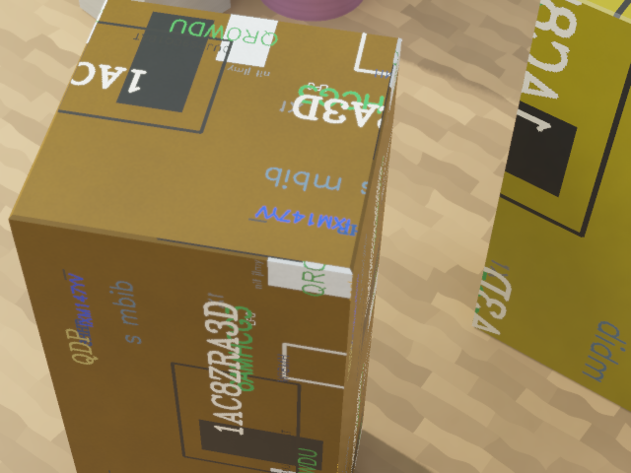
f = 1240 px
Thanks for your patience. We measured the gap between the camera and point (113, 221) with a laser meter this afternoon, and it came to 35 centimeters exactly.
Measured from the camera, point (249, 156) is 37 centimeters away.
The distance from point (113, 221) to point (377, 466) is 28 centimeters.
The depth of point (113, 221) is 35 centimeters.
